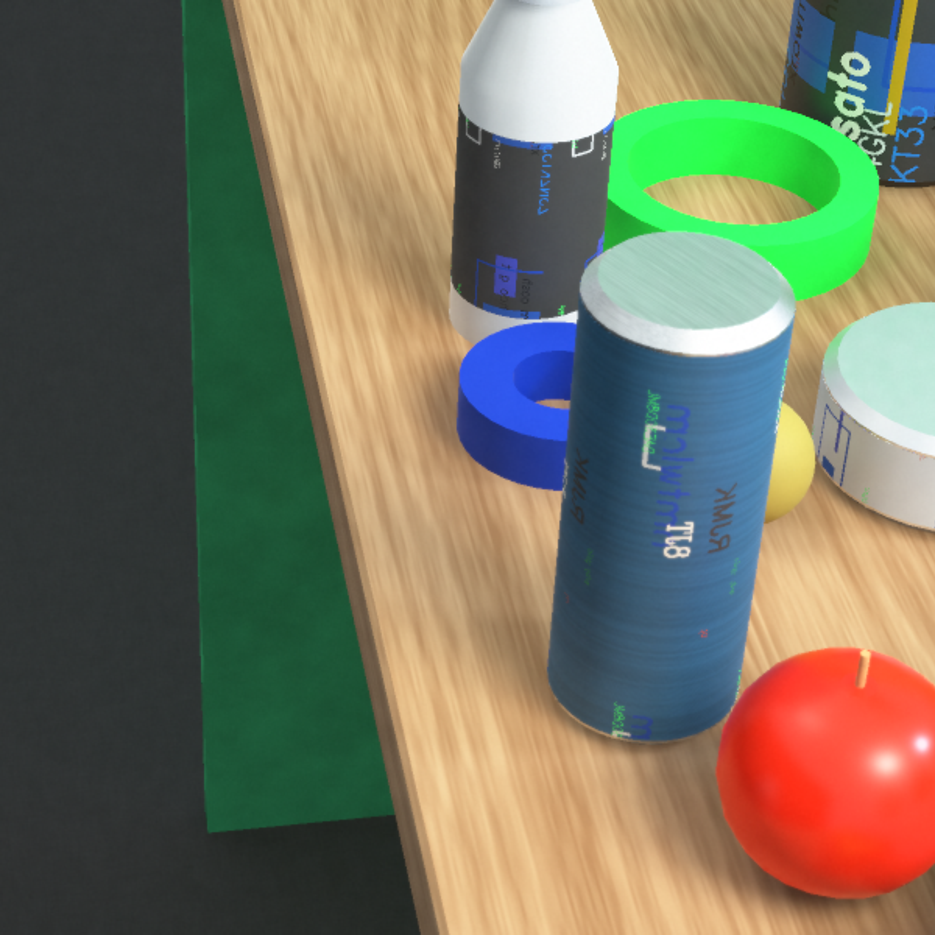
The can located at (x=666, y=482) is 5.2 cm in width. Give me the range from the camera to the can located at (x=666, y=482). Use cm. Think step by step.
Physical size ≈ 5.2 cm (from the question)
Edges: (564, 479), (768, 496)
Size in the image = √((768 − 564)² + (496 − 479)²) = 205 px
Focal length ≈ 2420 px
Distance = focal length × physical size ÷ size in the image = 2420 × 5.2 ÷ 205 = 61.4 cm
